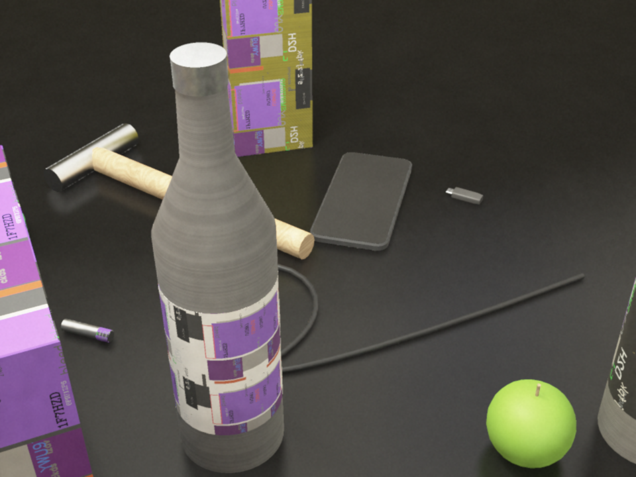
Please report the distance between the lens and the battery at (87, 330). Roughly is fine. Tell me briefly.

Approximately 29 inches.

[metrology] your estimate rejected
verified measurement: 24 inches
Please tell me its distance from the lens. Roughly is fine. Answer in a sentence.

No need to estimate: it's 24 inches.

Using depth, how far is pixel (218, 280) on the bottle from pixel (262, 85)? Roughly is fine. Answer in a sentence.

I get 14 inches.

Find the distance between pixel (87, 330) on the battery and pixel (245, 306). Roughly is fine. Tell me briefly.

Straight line: 8 inches.

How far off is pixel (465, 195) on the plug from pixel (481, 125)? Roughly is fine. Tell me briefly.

5 inches

